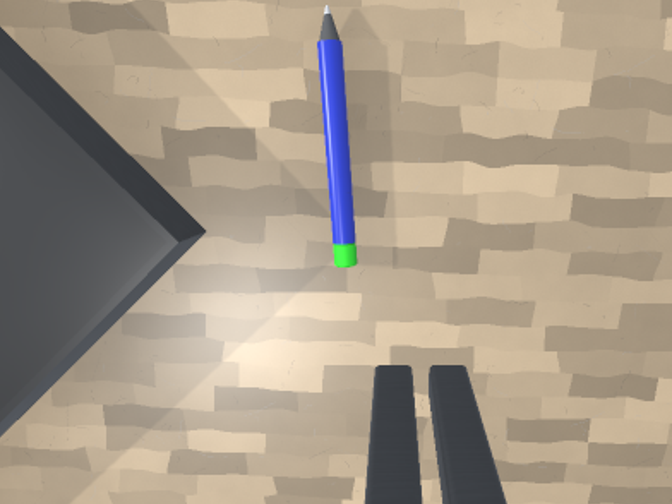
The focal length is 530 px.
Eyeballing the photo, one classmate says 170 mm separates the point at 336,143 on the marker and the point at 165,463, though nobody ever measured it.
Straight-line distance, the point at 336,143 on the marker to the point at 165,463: 233 mm.
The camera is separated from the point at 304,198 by 310 mm.
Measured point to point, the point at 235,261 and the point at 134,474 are 161 mm apart.
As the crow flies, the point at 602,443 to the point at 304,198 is 239 mm.
